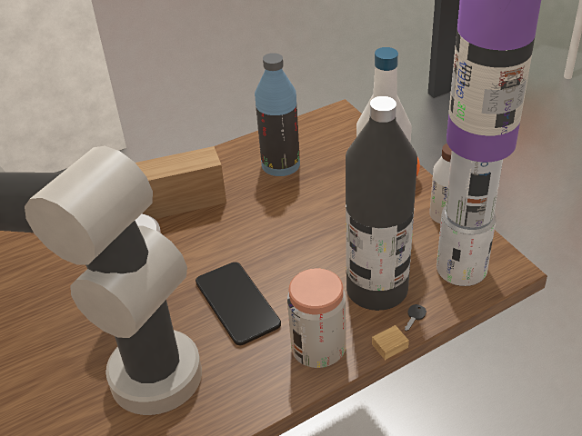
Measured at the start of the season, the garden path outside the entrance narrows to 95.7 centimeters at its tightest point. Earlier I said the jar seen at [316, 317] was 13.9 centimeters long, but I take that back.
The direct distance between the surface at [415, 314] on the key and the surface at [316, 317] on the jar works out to 18.3 centimeters.
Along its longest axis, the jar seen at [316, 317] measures 12.9 centimeters.
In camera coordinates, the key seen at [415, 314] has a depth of 108.7 centimeters.
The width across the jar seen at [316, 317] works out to 6.7 centimeters.
